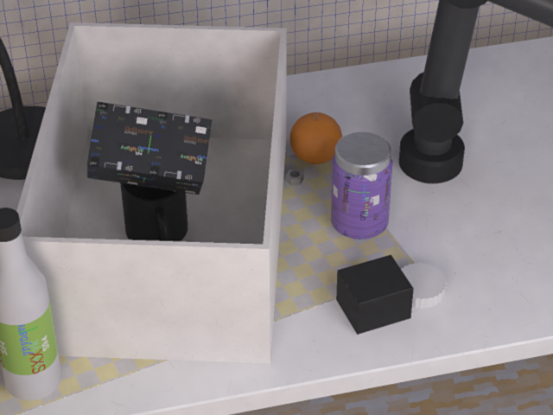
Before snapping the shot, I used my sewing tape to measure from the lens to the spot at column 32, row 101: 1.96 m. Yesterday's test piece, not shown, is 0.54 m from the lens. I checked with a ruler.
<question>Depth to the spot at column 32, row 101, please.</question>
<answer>1.96 m.</answer>
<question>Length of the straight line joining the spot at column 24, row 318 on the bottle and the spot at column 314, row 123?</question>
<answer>0.49 m.</answer>
